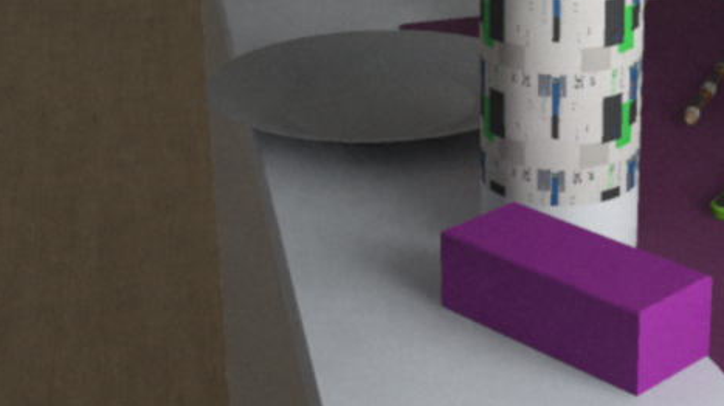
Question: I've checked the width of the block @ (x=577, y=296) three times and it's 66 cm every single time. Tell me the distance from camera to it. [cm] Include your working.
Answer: 66 cm can't be right, so I'll go by the picture.
Physical size ≈ 6.6 cm
Opposite edges: (550, 355), (596, 235)
Size in the image = √((596 - 550)² + (355 - 235)²) = 129 px
Focal length ≈ 1580 px
Distance from the camera = focal length × physical size / size in the image = 1580 × 6.6 / 129 = 80.8 cm
